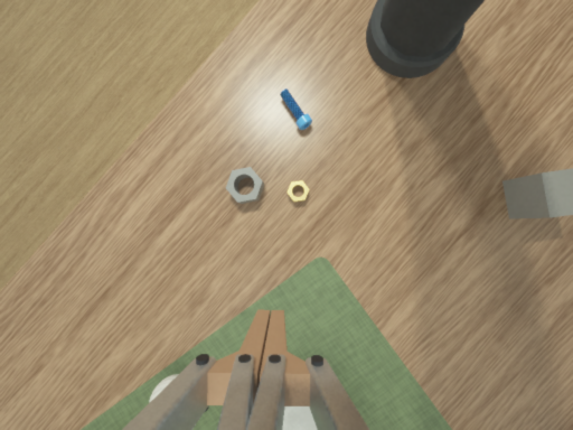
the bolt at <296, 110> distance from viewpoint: 9.5 in
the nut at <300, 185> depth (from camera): 9.4 in
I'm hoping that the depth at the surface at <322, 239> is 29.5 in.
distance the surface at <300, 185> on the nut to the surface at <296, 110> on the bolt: 3 in
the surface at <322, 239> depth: 9.7 in
